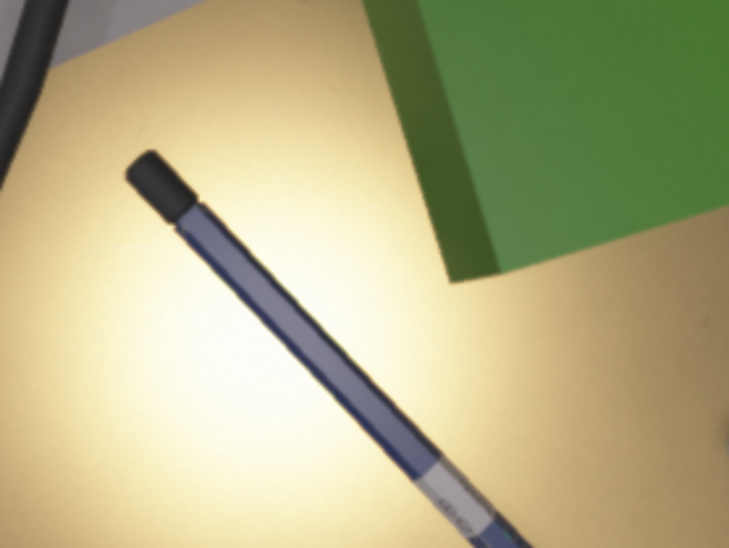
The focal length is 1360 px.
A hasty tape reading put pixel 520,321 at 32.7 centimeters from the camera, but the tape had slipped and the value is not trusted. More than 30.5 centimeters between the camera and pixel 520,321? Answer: Nope
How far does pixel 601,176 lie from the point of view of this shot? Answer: Around 19.1 centimeters
